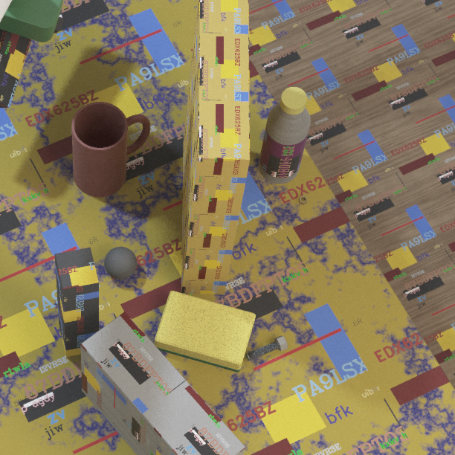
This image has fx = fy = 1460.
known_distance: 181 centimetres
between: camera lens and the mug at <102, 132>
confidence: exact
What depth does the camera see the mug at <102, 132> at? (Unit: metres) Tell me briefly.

It's 1.81 m.

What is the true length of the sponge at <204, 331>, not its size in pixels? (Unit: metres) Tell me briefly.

0.11 m.

